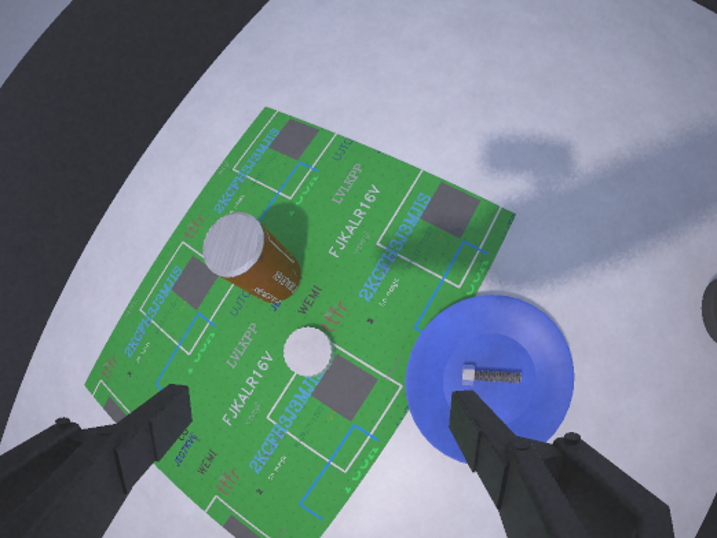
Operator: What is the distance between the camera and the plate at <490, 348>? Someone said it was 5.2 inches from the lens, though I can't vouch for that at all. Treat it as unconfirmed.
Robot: Roughly 16.2 inches.
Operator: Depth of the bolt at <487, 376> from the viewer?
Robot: Close to 15.4 inches.
